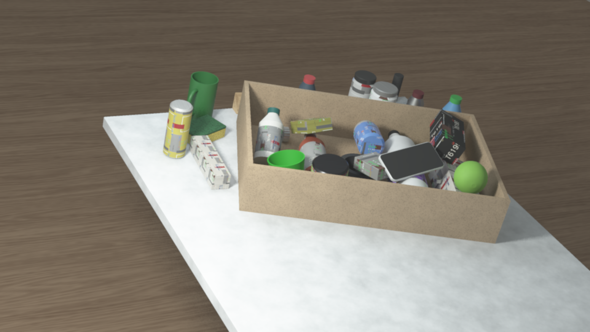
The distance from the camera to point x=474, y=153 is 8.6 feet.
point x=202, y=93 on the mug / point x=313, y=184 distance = 1.4 feet
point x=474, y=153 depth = 8.6 feet
